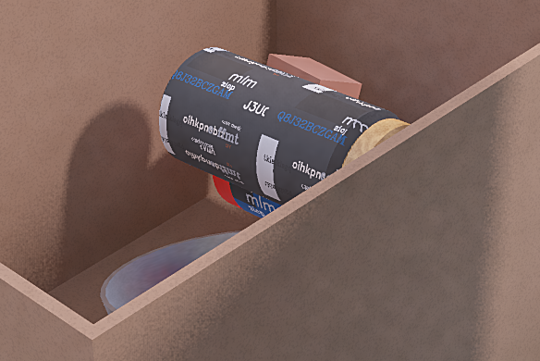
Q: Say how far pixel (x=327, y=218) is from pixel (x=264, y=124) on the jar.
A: 14.5 centimetres
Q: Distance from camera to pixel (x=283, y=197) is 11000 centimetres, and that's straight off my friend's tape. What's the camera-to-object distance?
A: Roughly 82.9 centimetres. The 11000 centimetres figure must have the wrong number or unit.
